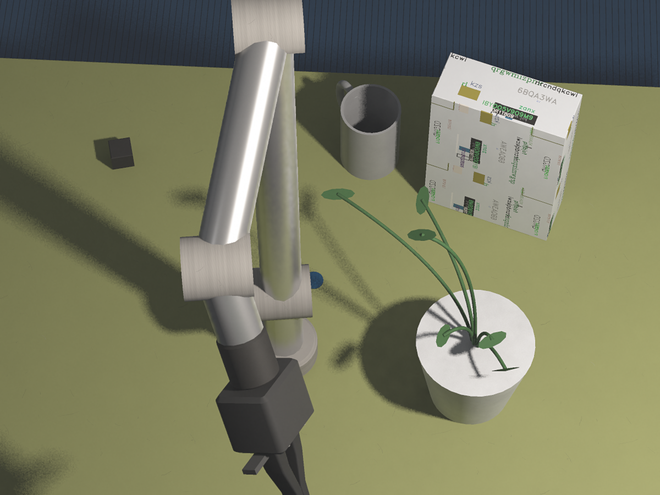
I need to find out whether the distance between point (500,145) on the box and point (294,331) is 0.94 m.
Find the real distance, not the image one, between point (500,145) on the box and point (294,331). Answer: Roughly 0.31 m.
